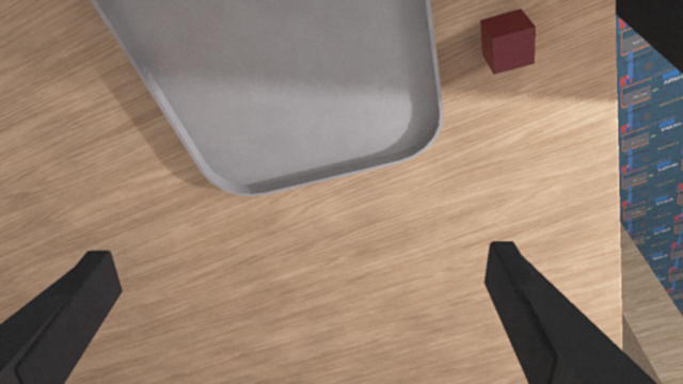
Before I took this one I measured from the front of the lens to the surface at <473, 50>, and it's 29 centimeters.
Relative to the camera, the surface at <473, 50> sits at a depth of 29 centimeters.
